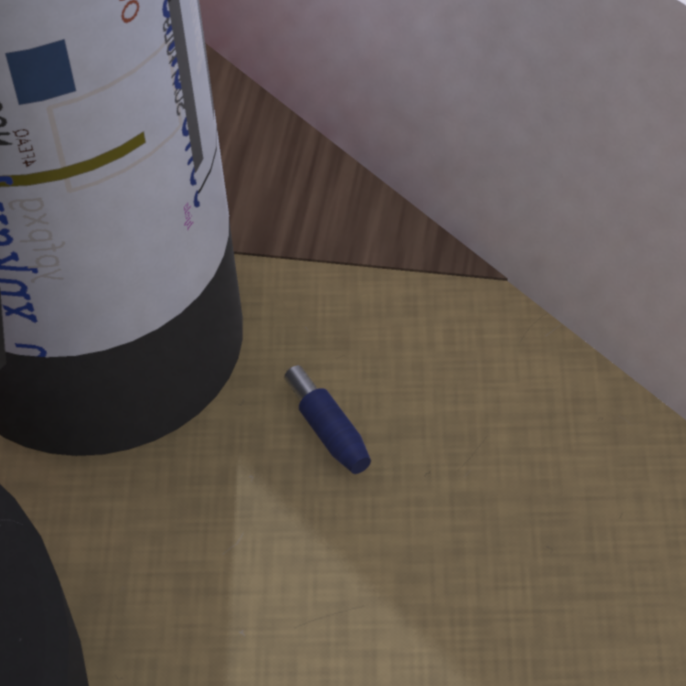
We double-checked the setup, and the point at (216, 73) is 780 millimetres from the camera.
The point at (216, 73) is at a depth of 780 millimetres.
